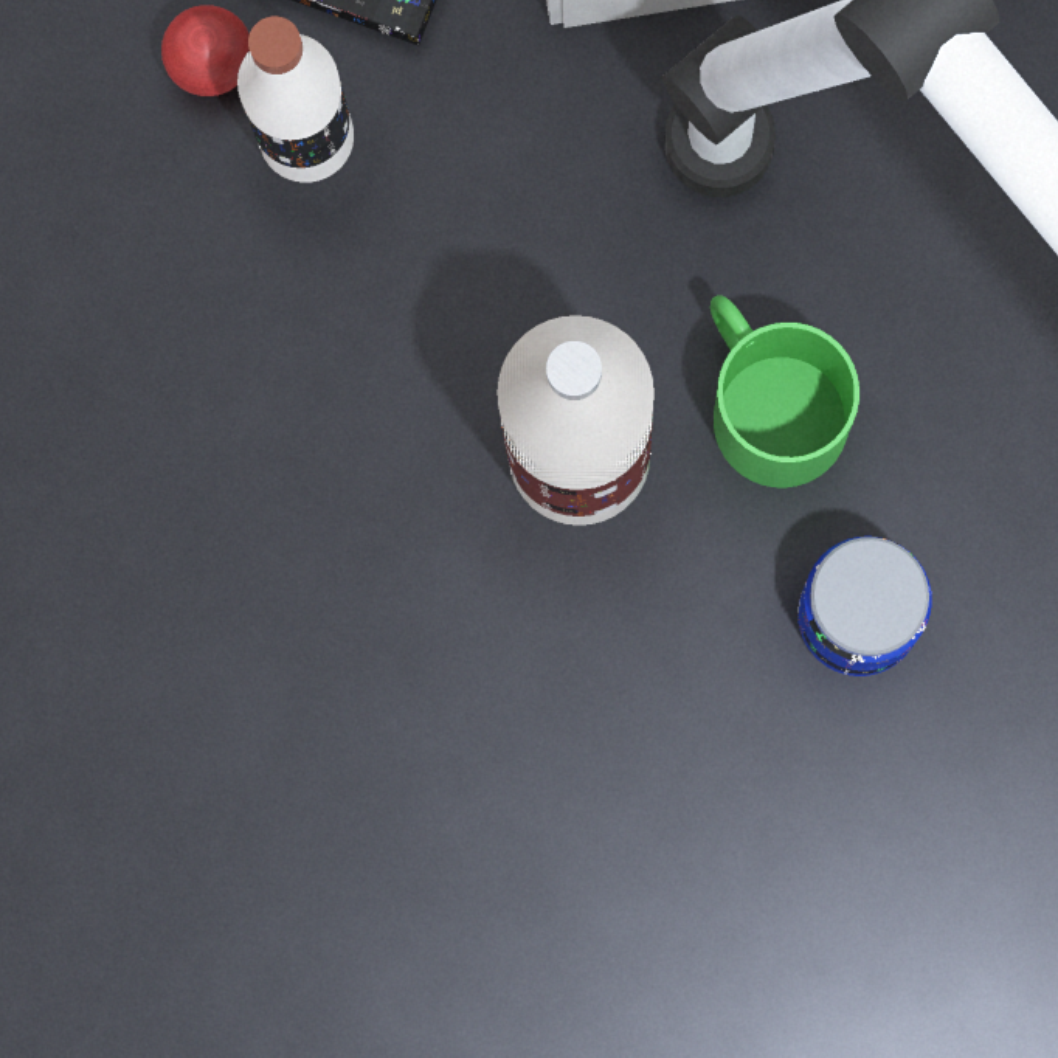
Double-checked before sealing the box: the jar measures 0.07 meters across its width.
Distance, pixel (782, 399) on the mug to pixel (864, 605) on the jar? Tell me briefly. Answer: 0.17 meters
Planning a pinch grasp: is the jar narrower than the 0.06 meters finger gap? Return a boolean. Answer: False
